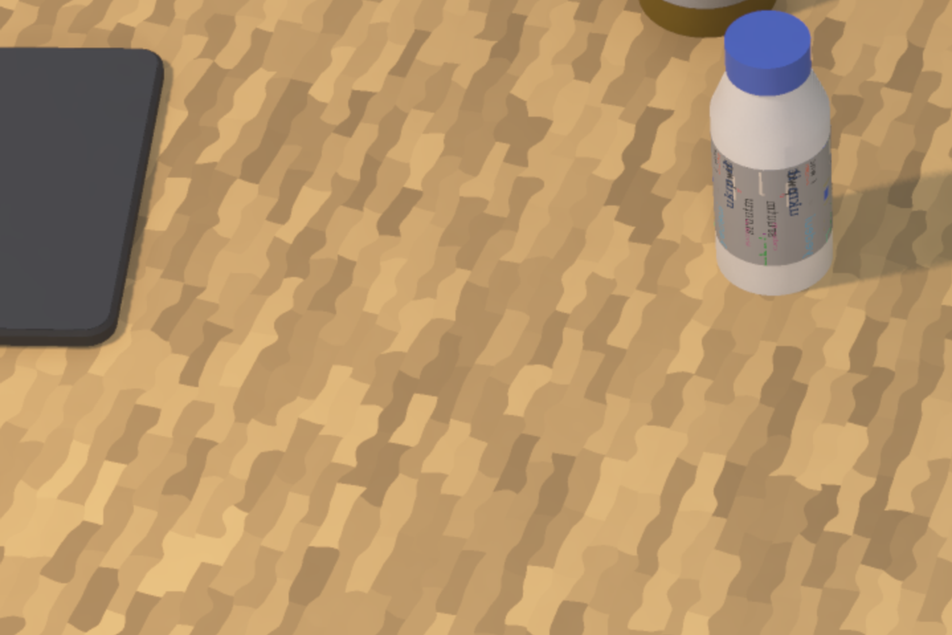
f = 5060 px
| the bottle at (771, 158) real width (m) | 0.04 |
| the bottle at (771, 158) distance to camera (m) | 1.76 |
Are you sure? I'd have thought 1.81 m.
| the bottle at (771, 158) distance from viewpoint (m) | 1.76 |
